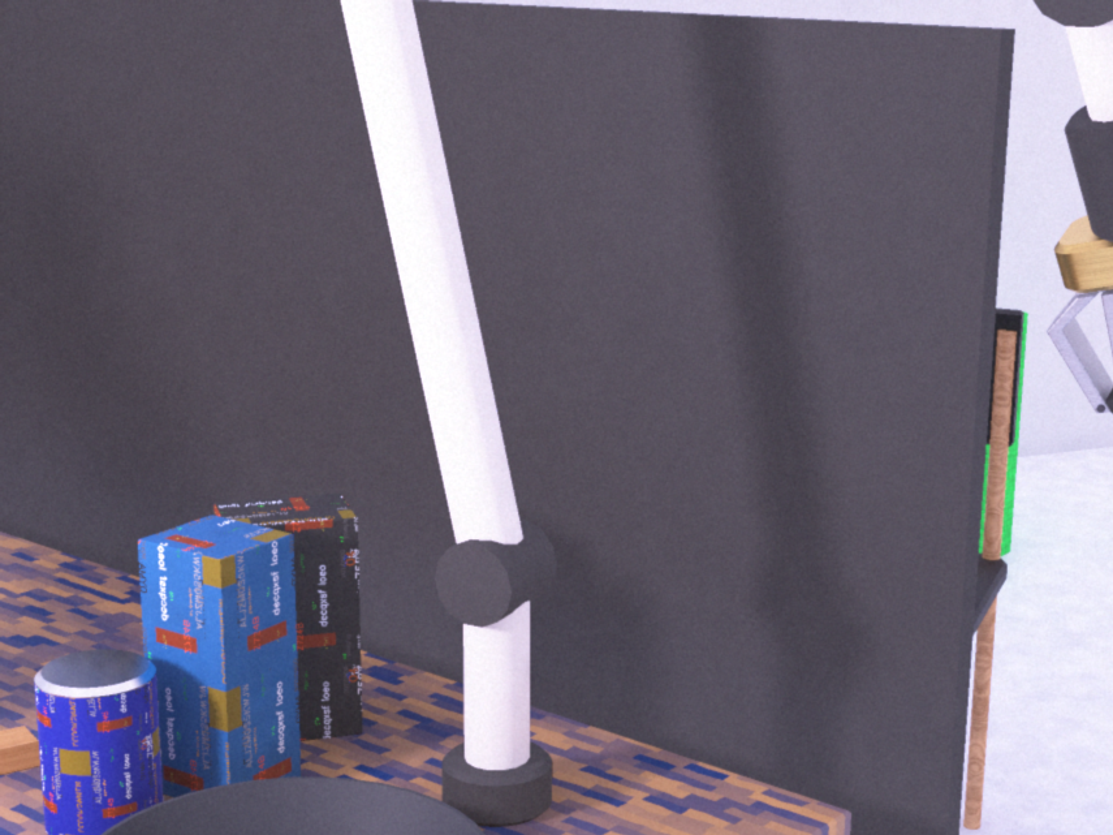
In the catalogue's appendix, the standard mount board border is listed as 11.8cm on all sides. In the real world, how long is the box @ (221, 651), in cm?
About 17.6cm.

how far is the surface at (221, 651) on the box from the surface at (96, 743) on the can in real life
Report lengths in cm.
About 9.5cm.

